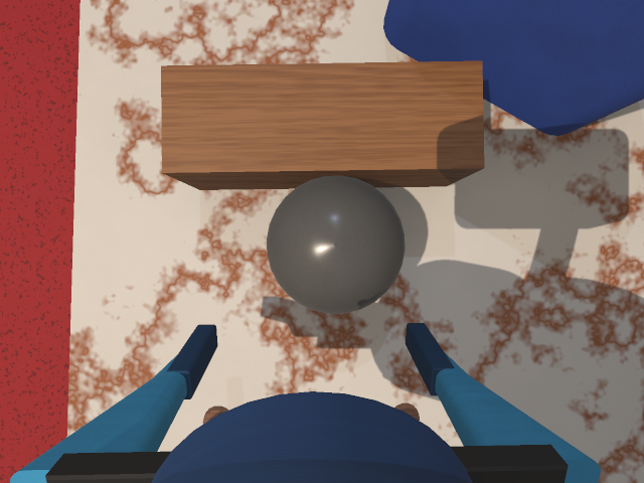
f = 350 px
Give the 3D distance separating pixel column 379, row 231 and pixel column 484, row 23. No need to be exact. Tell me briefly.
~4 inches

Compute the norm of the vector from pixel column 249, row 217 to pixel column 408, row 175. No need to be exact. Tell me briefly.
3 inches

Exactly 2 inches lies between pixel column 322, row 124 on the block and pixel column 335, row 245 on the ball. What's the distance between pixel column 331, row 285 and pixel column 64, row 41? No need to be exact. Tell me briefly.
8 inches

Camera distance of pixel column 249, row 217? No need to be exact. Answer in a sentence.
The depth is 7 inches.

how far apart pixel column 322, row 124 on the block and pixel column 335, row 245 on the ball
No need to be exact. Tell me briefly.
2 inches

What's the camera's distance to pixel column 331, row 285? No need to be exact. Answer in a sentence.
It's 5 inches away.

